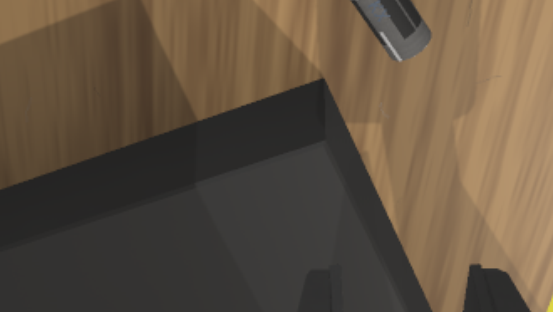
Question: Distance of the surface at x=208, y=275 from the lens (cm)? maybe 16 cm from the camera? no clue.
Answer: Around 18.8 cm.

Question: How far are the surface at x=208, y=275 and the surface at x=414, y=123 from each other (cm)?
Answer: Around 6.1 cm.

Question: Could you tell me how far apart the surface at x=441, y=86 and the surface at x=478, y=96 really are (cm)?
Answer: Around 0.9 cm.

